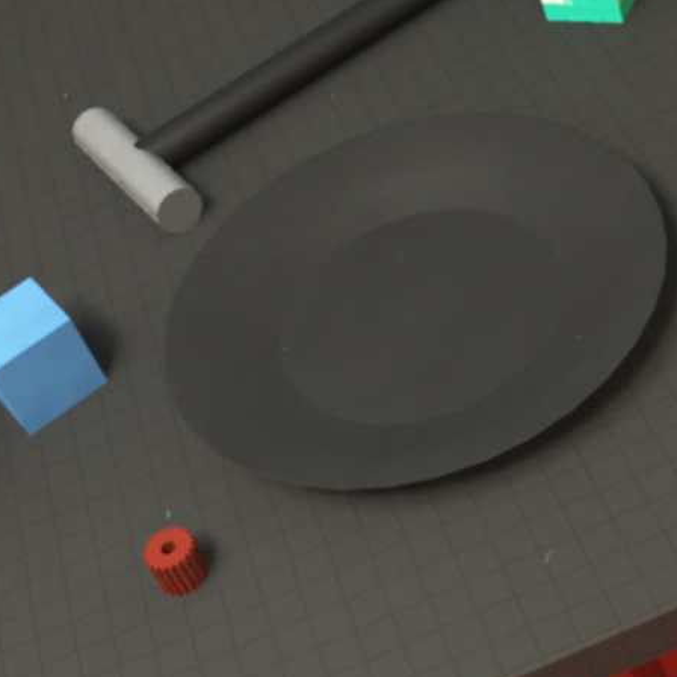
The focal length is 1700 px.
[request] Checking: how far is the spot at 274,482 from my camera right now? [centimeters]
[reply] 77.9 cm or so.
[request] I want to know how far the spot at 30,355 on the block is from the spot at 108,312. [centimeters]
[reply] It comes to 7.9 cm.
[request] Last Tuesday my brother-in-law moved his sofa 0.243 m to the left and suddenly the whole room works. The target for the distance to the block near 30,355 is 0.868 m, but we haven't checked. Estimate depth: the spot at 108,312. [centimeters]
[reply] 89.9 cm.
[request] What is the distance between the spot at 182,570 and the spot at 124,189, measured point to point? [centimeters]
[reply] My estimate is 27.9 cm.
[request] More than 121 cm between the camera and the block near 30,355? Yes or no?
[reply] no
